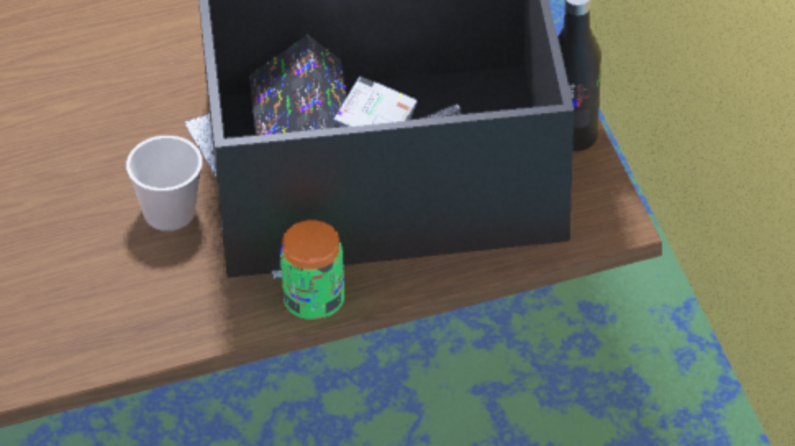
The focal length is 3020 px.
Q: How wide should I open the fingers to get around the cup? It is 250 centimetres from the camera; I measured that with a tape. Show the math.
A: Distance from the camera = 250.0 cm (your figure)
Endpoints: (133, 183), (197, 183)
Apparent size = 197 − 133 = 64 px
True size = distance from the camera × apparent size / focal length = 250.0 × 64 / 3020 = 5.3 cm
